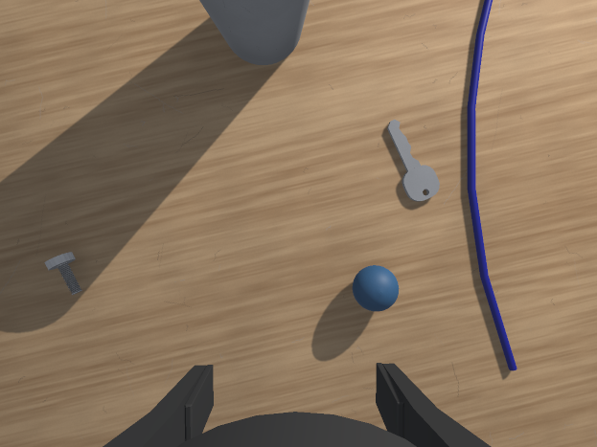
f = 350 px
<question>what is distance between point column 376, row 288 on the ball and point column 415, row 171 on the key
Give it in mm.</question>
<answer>Around 76mm</answer>
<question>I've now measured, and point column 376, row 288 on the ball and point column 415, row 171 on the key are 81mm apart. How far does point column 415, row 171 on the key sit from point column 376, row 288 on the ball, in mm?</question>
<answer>81mm</answer>
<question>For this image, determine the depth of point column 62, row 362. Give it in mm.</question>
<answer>Around 230mm</answer>
